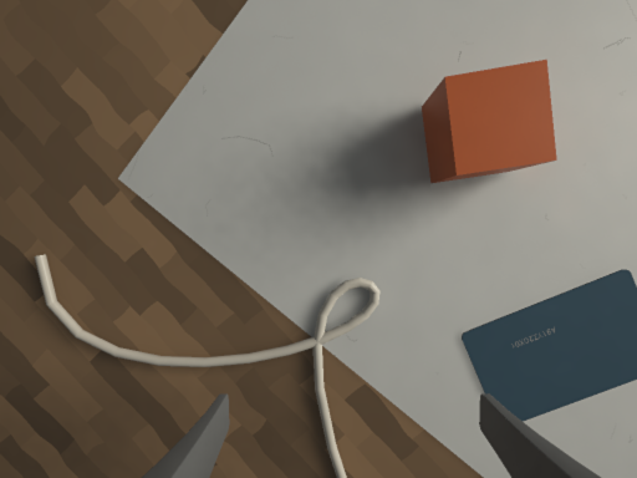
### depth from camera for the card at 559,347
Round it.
About 7 inches.

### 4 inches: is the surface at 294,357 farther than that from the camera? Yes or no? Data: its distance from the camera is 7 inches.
Yes.

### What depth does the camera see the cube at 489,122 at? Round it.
About 5 inches.

